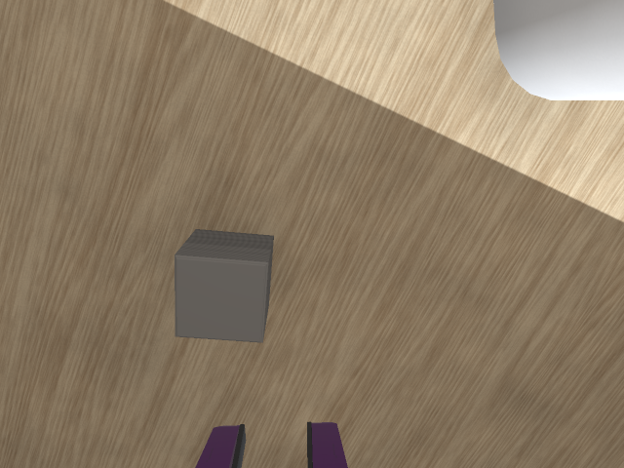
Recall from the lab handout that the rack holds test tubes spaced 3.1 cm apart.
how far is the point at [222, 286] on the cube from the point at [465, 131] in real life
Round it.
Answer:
approximately 12 cm
